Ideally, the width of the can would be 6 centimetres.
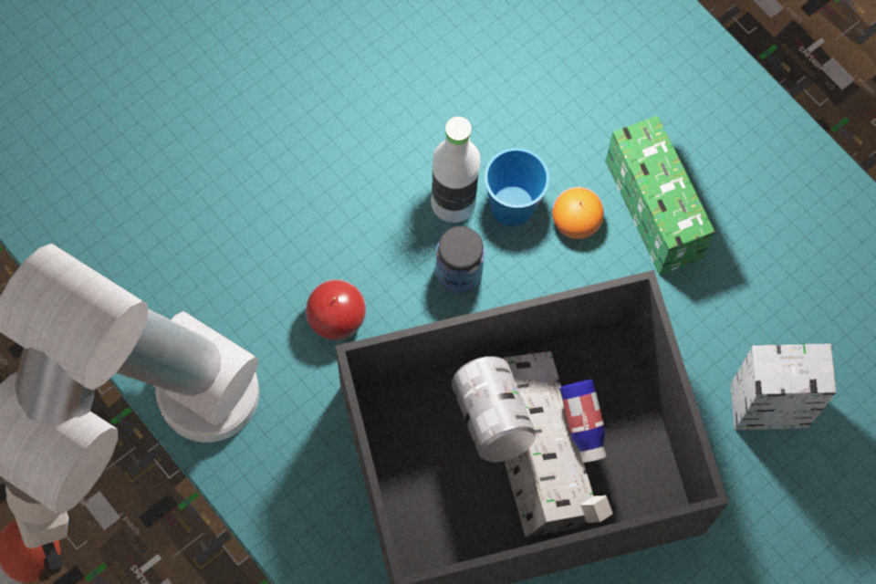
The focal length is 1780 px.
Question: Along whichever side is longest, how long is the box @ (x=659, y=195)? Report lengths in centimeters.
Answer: 20

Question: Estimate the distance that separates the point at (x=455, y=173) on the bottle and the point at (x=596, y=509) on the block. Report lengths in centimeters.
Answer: 45

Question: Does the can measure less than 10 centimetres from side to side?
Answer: Yes.

